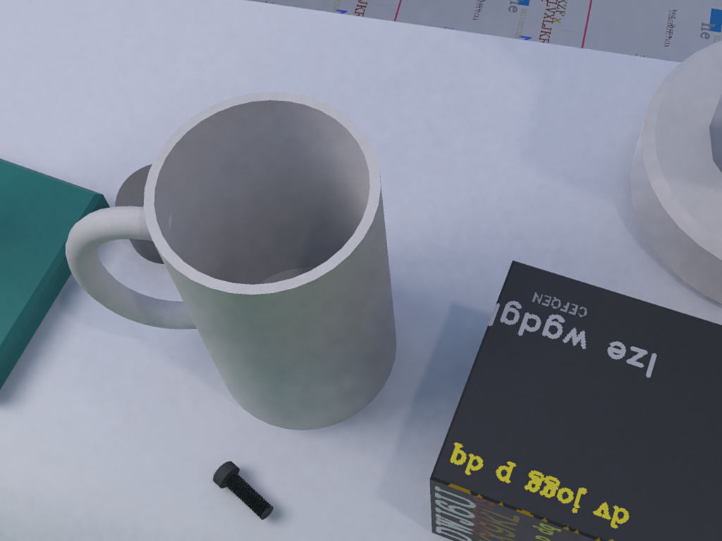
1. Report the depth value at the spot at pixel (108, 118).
0.446 m
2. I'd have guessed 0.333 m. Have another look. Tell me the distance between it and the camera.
0.446 m
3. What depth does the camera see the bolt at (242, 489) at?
0.358 m
